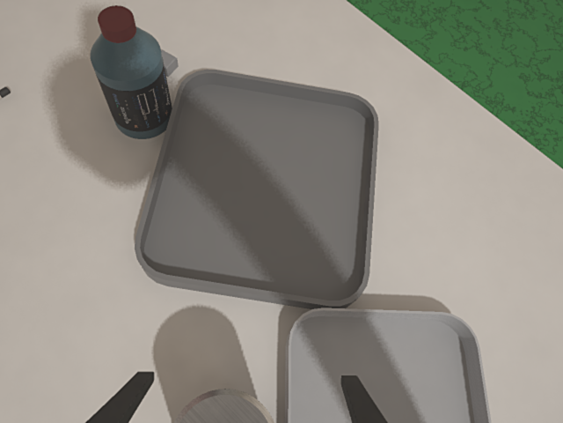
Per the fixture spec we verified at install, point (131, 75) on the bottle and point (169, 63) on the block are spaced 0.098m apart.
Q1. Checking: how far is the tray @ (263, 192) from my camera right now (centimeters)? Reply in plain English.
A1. The range from the camera to the tray @ (263, 192) is 39.9cm.

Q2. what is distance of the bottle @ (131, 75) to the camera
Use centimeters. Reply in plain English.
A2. The camera is separated from the bottle @ (131, 75) by 34.1cm.

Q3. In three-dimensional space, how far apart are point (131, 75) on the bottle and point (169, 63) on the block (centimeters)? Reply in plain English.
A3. Going straight from point (131, 75) on the bottle to point (169, 63) on the block covers 9.8cm.

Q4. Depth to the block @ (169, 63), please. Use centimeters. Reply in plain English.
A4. Measured from the camera, the block @ (169, 63) is 43.2cm away.

